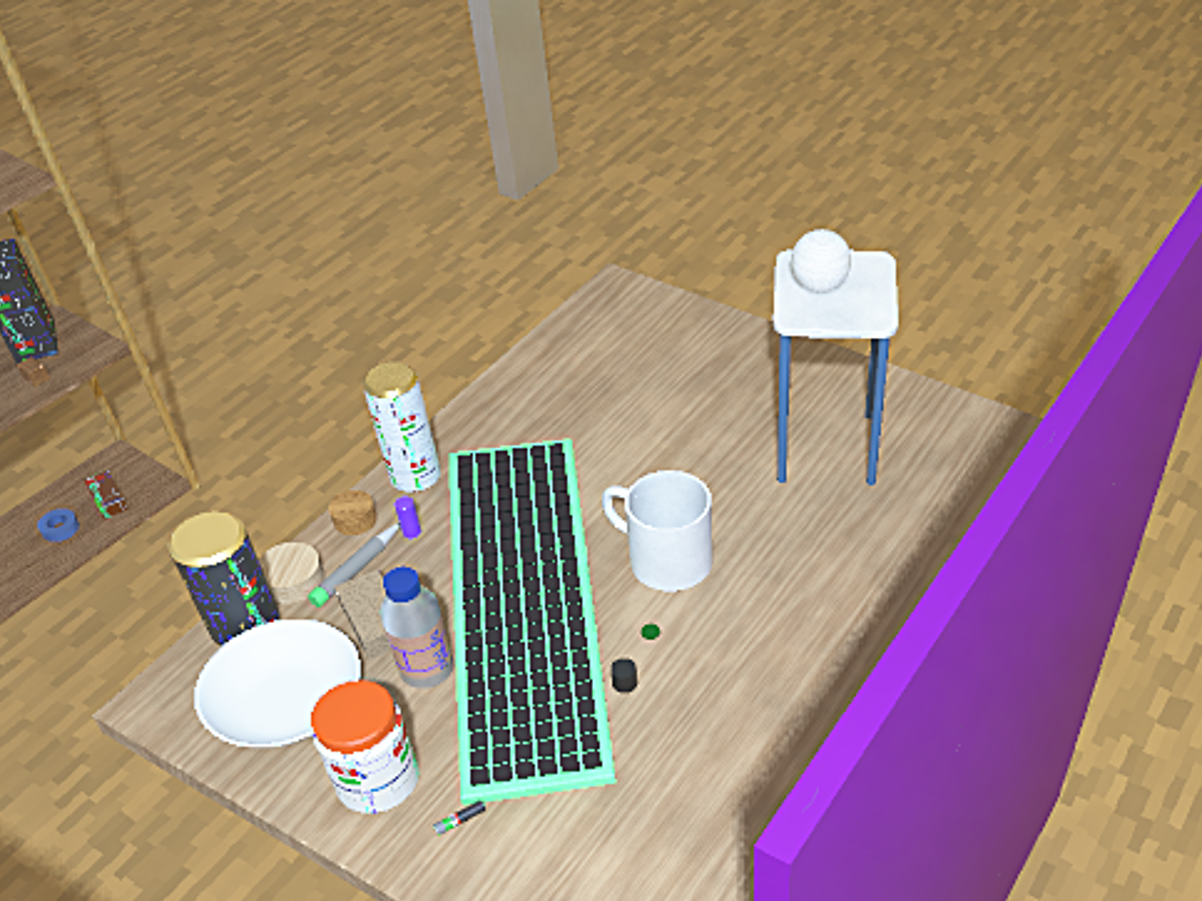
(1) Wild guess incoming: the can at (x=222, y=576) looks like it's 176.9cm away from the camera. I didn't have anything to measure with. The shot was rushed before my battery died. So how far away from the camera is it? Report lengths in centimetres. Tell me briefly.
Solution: Depth: 114.8cm.
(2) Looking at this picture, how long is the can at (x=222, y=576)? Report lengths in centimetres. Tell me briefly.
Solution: Roughly 11.2cm at its longest.
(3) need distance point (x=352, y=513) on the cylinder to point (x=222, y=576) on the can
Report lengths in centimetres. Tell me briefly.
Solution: Roughly 18.5cm in a straight line.
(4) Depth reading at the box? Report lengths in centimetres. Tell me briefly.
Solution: Roughly 121.8cm from the viewpoint.
